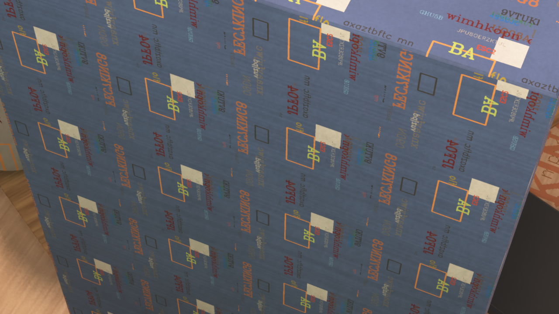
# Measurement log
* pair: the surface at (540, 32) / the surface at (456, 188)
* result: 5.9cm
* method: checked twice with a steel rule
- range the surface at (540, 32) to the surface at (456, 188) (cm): 5.9
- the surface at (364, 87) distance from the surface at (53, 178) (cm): 17.3
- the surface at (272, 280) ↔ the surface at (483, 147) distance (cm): 14.2
